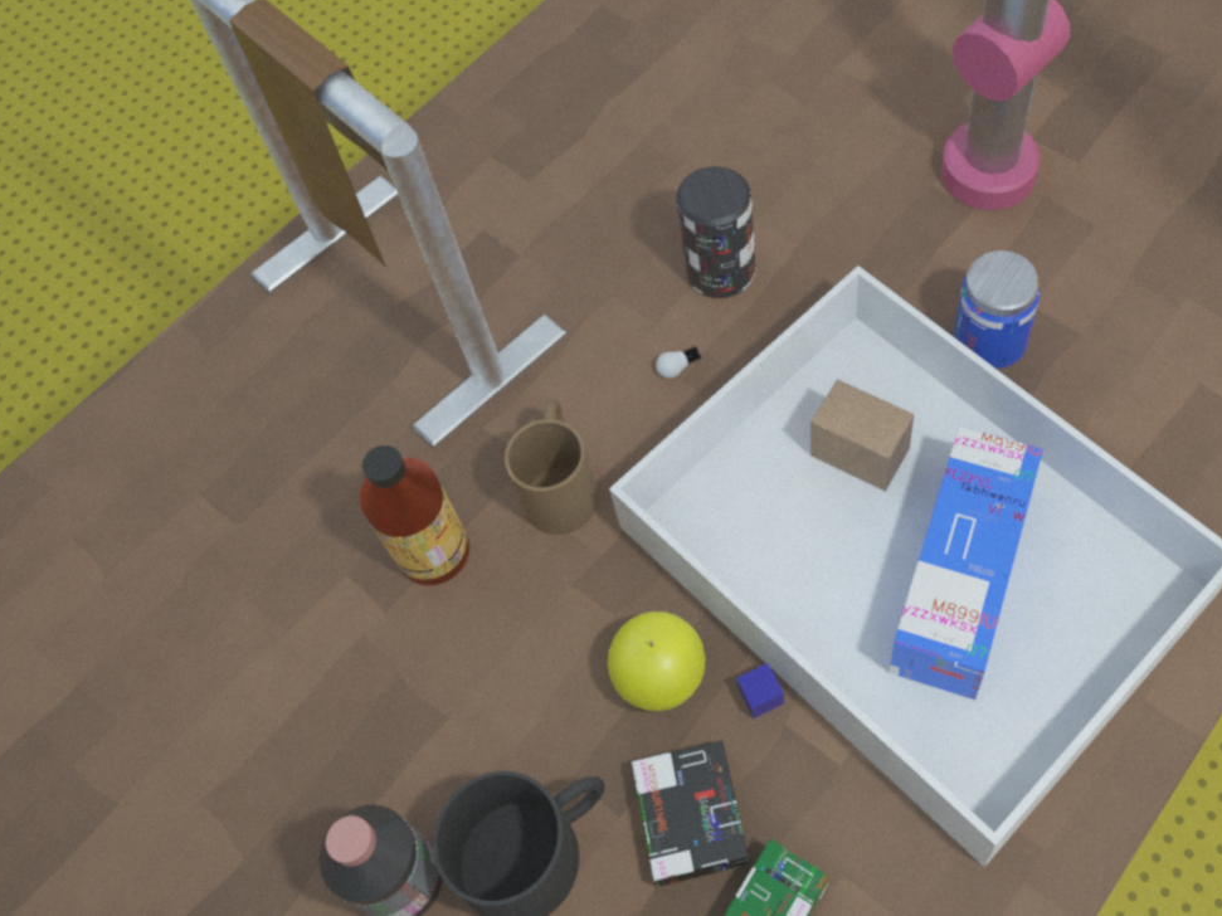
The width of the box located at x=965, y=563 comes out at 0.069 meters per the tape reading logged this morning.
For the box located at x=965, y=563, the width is 0.069 meters.
